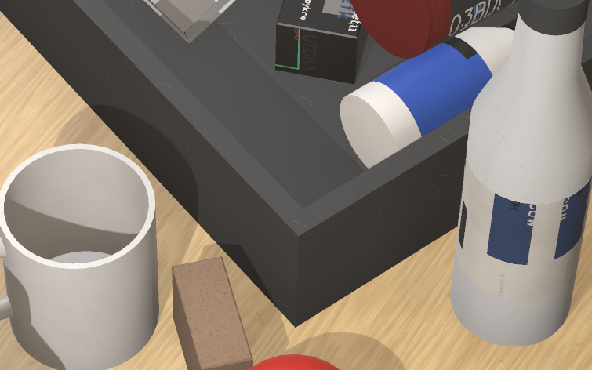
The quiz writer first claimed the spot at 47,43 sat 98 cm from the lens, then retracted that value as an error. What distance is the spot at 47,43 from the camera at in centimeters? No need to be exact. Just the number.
137

